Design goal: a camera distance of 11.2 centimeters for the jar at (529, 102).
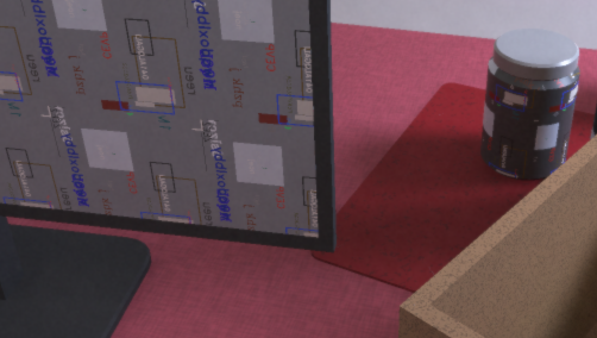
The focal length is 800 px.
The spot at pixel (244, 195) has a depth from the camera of 46.4 centimeters.
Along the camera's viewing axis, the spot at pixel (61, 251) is 62.1 centimeters out.
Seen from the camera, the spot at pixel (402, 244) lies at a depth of 61.8 centimeters.
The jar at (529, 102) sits 62.6 centimeters from the camera.
